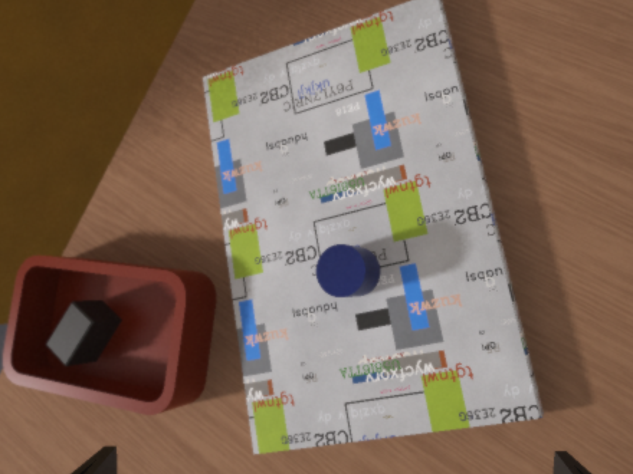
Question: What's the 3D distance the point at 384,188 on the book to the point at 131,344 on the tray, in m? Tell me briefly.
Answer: Approximately 0.208 metres.

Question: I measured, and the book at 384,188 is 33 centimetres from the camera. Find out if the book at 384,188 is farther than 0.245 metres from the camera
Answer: yes

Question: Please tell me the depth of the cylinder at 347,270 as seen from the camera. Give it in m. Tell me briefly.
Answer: It's 0.308 metres away.

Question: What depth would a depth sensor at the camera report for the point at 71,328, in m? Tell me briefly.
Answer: It's 0.394 metres away.

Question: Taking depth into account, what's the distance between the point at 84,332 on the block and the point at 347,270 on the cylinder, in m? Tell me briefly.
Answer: 0.191 metres

